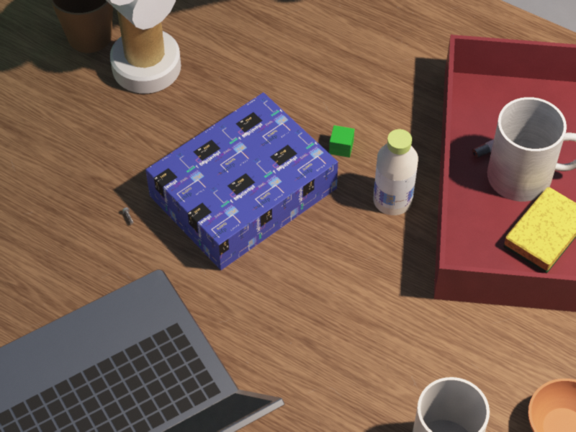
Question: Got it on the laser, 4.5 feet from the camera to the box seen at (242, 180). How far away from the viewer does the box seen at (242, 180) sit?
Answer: 4.5 feet

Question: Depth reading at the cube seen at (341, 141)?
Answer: 4.7 feet

